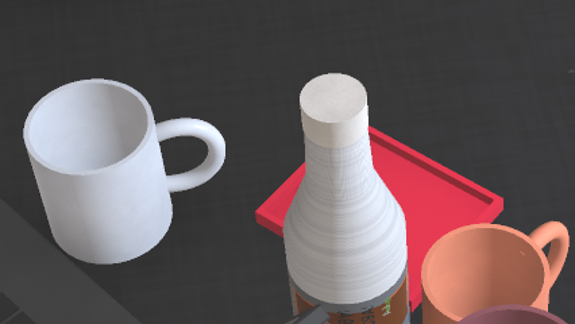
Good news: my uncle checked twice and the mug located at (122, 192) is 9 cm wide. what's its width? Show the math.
Physical span = 9.0 cm, as given
Answer: 9.0 cm
